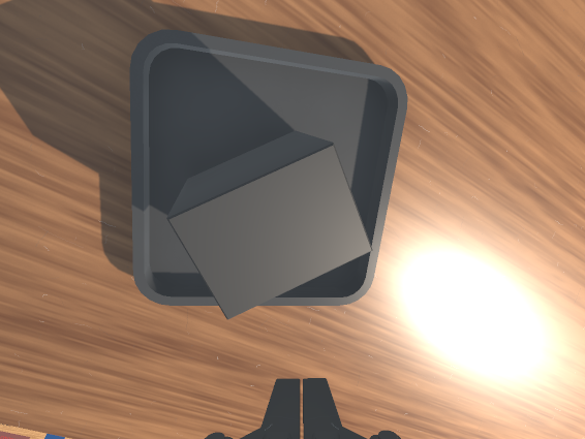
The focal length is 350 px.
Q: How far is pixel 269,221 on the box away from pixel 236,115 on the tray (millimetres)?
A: 100 millimetres
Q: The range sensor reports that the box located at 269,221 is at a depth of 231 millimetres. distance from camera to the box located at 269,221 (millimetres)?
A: 231 millimetres
